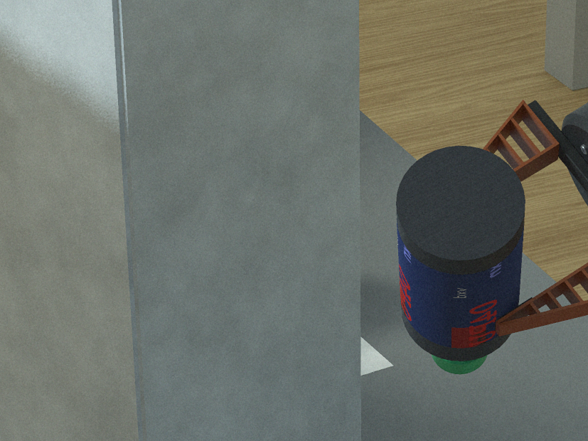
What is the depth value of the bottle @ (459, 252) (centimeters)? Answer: 98.5 centimeters
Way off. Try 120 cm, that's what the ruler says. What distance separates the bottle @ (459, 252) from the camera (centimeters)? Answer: 120 centimeters
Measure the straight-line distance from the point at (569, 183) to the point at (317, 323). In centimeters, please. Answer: 268.1 centimeters
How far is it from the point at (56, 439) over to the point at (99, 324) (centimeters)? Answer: 15.7 centimeters
